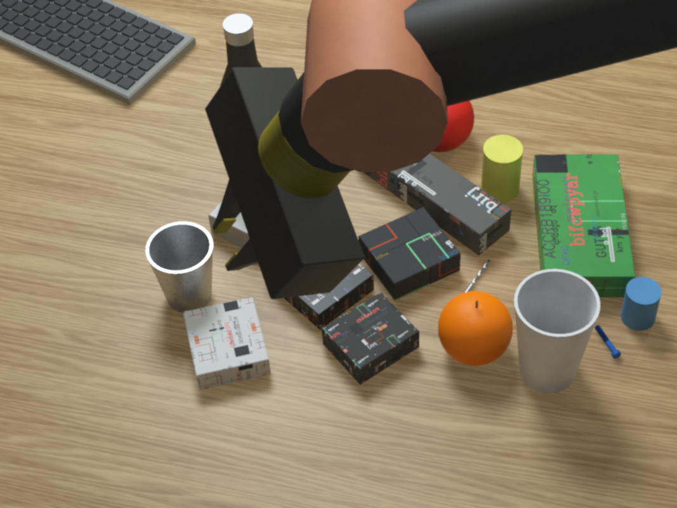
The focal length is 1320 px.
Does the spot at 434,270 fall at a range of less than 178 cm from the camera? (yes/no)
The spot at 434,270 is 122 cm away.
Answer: Yes
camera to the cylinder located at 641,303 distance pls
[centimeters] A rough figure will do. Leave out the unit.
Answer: 116
